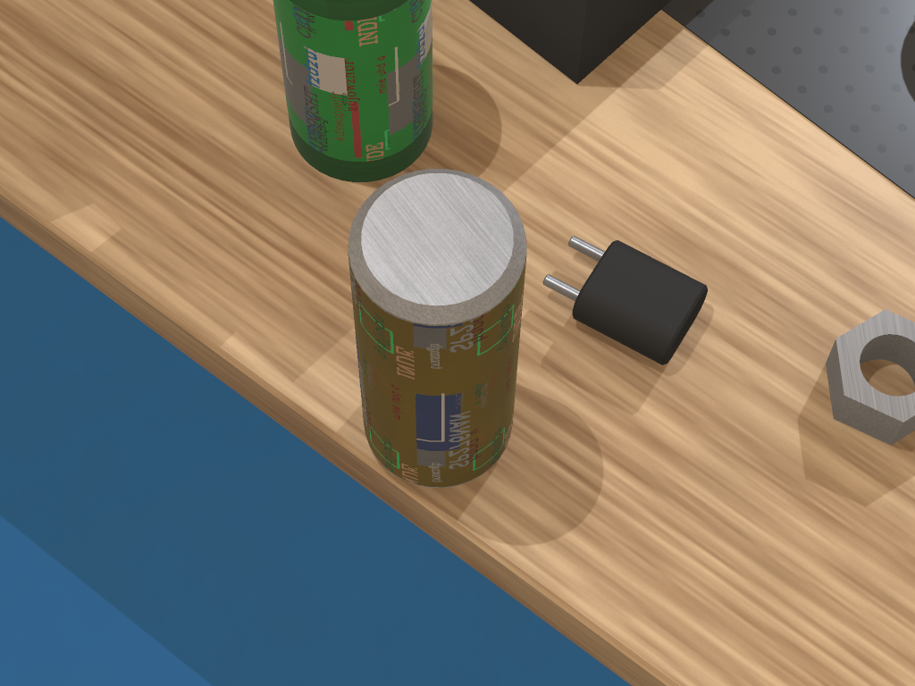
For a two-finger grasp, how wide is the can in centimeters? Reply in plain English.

That'd be about 5.1 cm.

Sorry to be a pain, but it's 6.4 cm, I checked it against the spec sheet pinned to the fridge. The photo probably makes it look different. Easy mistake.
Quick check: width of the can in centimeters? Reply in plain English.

6.4 cm

